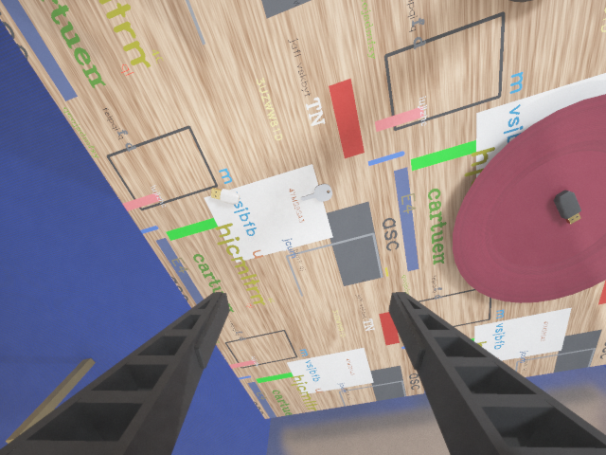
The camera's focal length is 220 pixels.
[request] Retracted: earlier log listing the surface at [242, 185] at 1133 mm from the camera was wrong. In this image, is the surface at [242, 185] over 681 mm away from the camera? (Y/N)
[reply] N.
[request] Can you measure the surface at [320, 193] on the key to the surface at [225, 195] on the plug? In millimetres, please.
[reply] 116
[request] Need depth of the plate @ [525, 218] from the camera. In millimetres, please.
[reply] 286
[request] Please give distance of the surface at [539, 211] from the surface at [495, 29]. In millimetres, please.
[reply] 215
